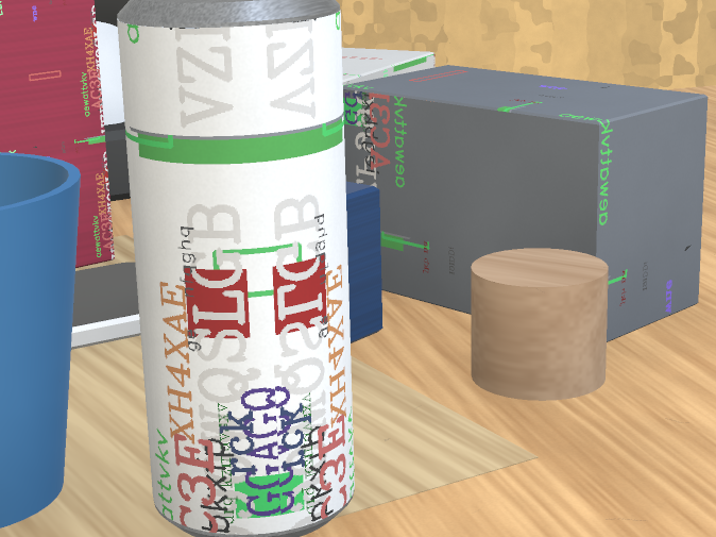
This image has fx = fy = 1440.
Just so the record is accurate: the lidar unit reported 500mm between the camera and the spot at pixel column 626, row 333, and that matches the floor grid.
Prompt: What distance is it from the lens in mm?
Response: 500mm

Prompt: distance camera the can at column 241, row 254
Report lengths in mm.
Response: 332mm

